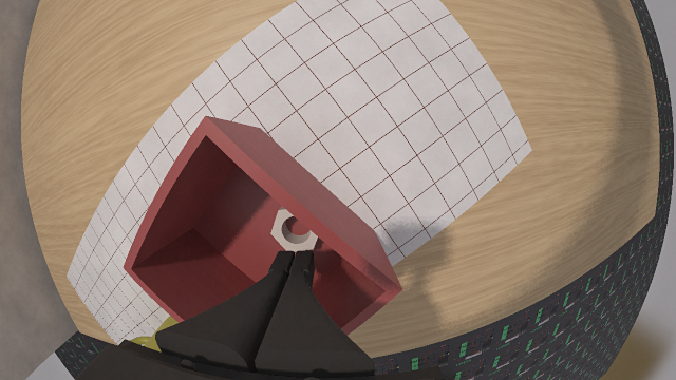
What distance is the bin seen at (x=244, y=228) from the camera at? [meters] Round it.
0.19
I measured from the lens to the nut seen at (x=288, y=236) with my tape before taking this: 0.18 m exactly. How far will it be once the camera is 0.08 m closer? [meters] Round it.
0.1
